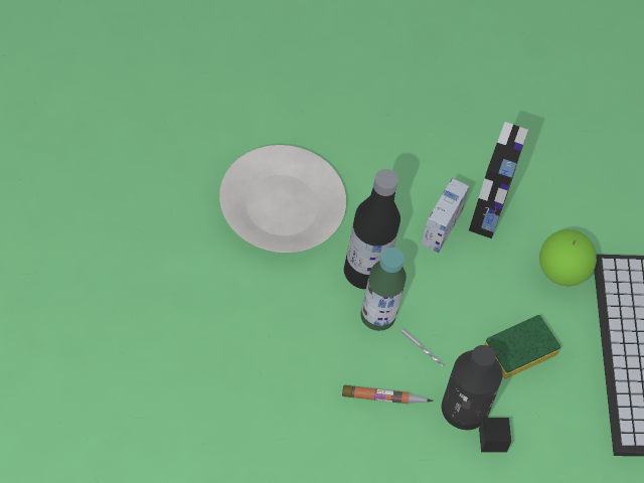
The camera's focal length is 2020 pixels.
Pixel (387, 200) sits 2.6 m from the camera.
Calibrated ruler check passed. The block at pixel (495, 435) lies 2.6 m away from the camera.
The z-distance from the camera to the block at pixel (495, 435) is 2.6 m.
